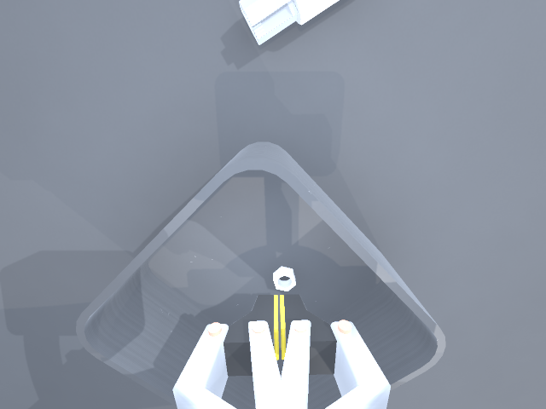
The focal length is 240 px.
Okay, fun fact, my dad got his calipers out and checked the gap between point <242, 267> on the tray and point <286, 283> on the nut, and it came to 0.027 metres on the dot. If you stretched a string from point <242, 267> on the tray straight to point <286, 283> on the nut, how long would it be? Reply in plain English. Using the given value, 0.027 metres.
